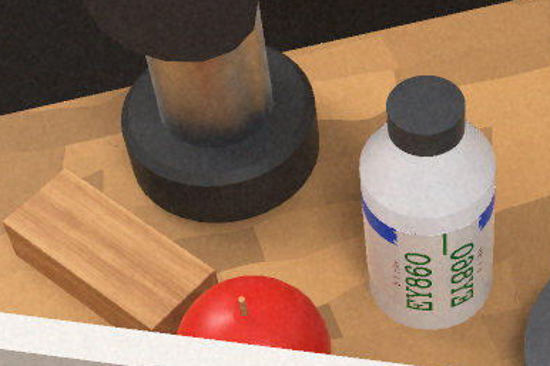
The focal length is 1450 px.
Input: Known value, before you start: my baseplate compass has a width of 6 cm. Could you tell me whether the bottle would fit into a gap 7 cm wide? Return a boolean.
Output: True
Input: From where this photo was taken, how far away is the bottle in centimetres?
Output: 56 cm.
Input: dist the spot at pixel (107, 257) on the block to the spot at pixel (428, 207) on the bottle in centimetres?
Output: 15 cm.
